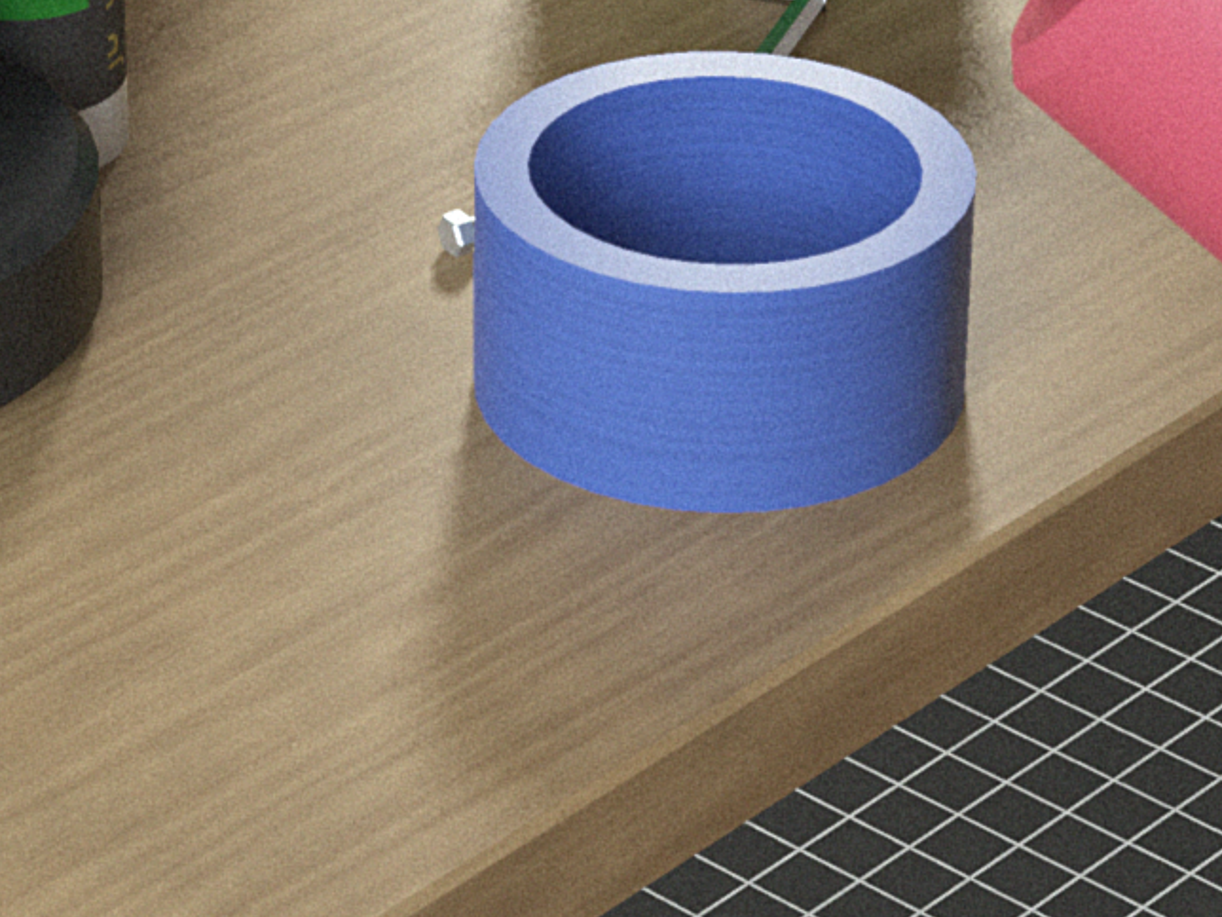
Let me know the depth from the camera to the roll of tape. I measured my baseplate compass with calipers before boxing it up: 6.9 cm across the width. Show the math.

Physical size ≈ 9.4 cm
Opposite edges: (475, 281), (968, 281)
Size in pixels = 968 - 475 = 493 px
Focal length ≈ 5760 px
Distance from the camera = focal length × physical size / size in pixels = 5760 × 9.4 / 493 = 109.8 cm
